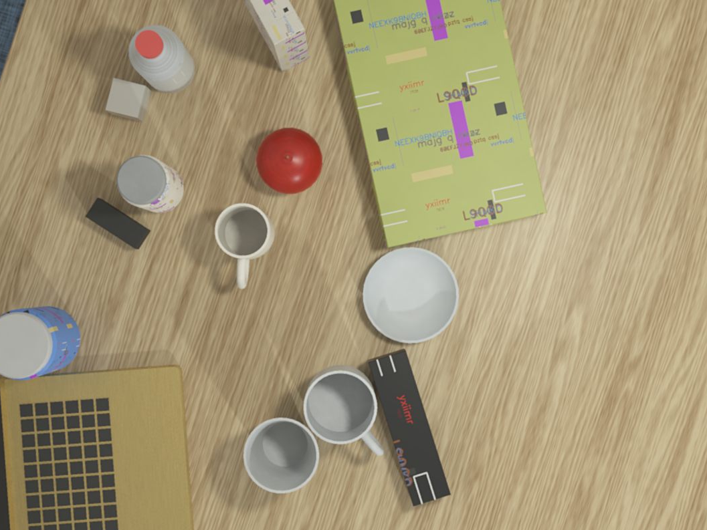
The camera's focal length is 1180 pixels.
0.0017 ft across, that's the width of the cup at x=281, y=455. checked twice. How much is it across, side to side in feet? Roughly 0.3 ft. The 0.0017 ft figure must have the wrong number or unit.
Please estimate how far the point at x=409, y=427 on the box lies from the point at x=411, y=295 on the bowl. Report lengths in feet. roughly 0.5 ft
